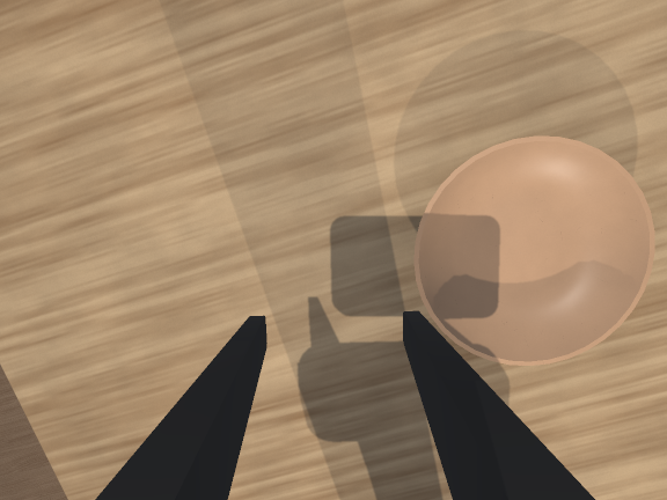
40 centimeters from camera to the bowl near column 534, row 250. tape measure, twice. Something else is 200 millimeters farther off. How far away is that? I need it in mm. Going by the figure you gave, it's 600 millimeters.
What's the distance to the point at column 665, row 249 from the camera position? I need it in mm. That's 397 millimeters.
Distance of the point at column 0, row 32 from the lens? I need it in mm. 399 millimeters from the camera.
